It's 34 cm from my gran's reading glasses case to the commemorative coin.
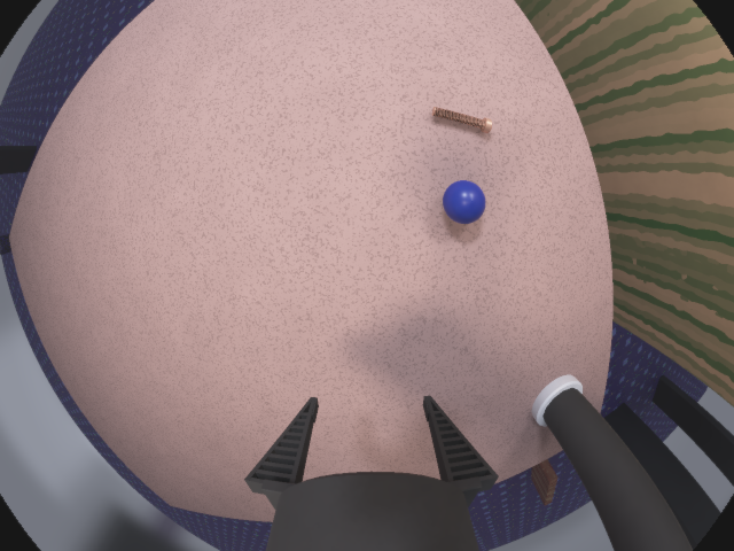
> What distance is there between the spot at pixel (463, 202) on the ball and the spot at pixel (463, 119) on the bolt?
~8.6 cm
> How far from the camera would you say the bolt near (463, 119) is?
~20.8 cm
